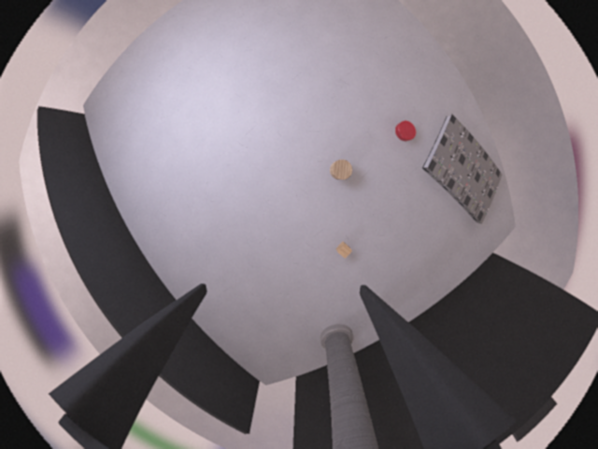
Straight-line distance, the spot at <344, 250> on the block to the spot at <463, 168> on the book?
approx. 14.3 in
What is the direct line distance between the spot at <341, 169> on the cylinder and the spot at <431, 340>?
approx. 26 in
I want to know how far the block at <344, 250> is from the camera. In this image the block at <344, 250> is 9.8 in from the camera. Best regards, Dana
9.8 in
